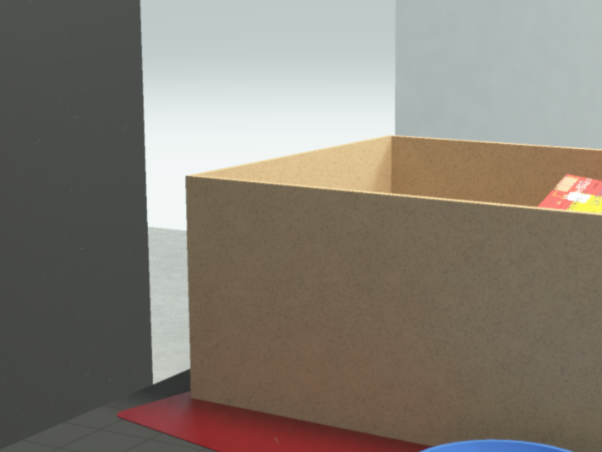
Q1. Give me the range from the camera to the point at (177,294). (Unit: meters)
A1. It's about 5.422 m away.

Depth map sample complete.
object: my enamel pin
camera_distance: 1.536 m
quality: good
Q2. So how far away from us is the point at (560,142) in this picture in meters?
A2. 5.273 m from the camera.

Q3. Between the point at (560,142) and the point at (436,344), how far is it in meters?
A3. Straight line: 4.496 m.

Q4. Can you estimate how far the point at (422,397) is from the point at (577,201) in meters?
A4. Straight line: 0.215 m.

